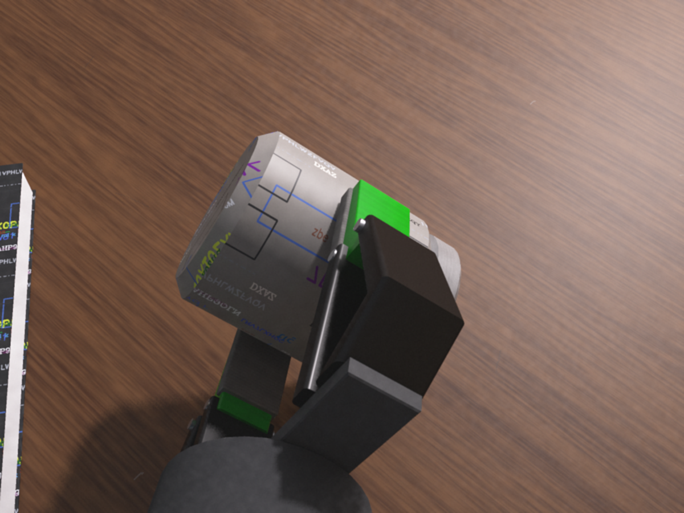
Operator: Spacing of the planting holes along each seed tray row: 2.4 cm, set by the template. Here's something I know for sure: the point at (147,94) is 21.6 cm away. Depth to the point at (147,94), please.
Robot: 21.6 cm
